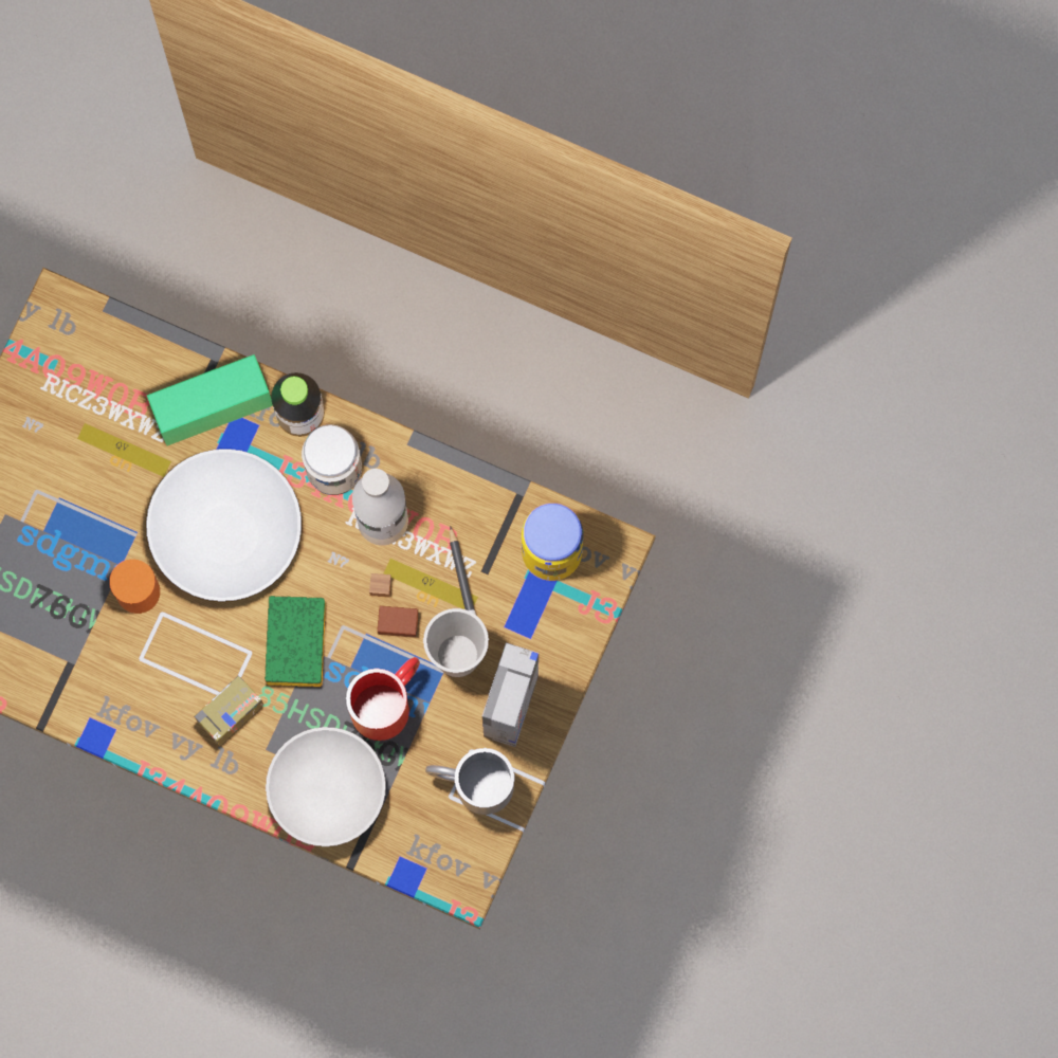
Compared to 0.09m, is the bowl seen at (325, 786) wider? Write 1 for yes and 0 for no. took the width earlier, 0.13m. 1
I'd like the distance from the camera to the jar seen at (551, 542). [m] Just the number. 4.35
